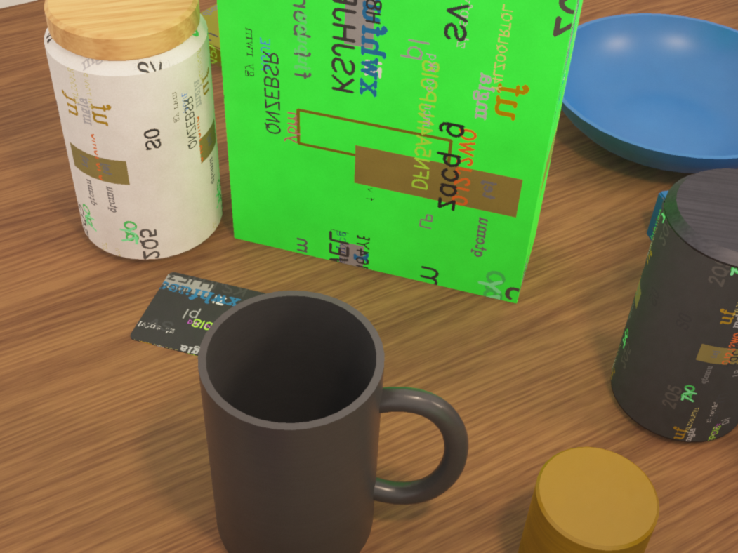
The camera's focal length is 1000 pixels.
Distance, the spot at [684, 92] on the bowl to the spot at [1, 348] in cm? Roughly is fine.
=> 48 cm
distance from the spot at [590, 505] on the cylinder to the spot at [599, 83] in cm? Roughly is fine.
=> 39 cm
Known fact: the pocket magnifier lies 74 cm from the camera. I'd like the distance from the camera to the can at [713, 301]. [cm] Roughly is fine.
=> 42 cm
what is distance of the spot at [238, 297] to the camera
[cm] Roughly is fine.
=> 55 cm
